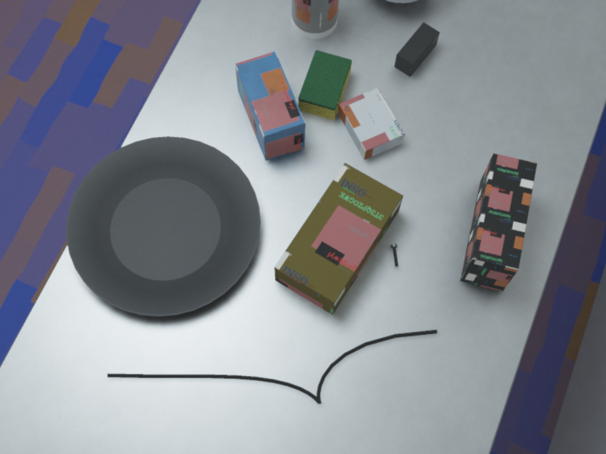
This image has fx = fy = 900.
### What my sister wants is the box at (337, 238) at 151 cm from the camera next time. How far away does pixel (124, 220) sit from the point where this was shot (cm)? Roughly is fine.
124 cm

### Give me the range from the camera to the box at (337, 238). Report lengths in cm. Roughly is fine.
118 cm

